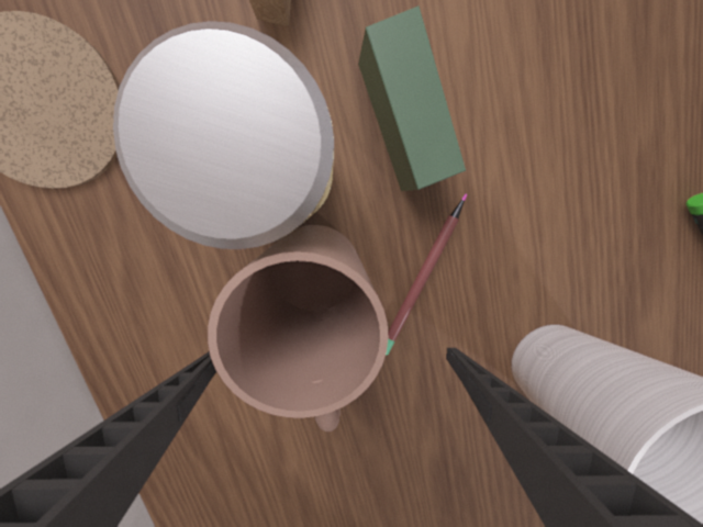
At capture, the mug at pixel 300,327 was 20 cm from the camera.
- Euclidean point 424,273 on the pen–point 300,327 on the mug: 9.9 cm
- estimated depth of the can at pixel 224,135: 9.2 cm
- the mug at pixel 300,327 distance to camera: 20 cm
